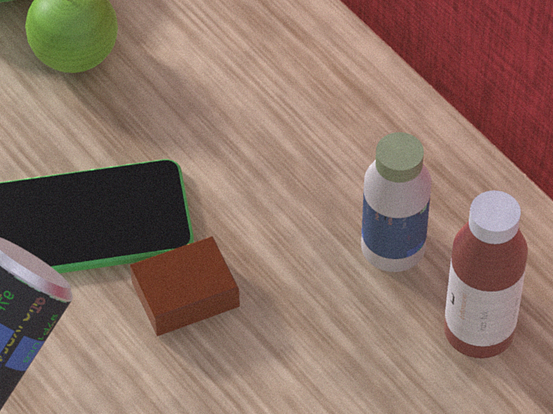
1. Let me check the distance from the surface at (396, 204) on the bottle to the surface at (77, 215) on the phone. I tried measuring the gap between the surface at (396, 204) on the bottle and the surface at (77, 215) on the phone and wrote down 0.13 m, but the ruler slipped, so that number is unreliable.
About 0.22 m
